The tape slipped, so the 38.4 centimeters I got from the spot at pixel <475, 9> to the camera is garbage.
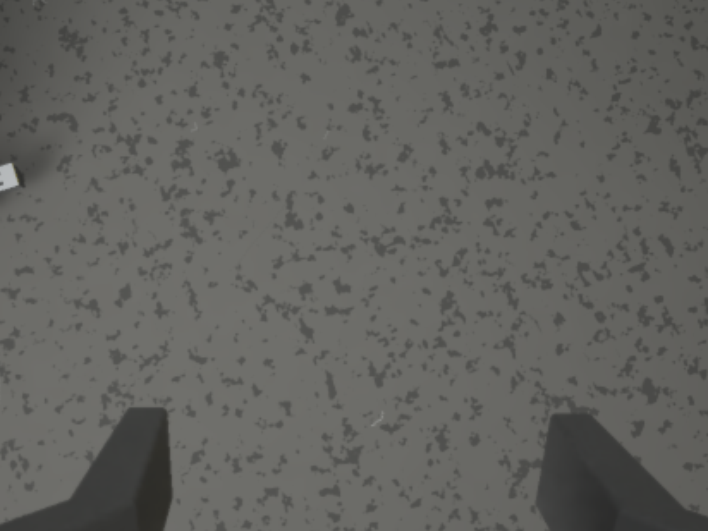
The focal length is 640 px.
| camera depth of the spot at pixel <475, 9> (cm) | 24.6 |
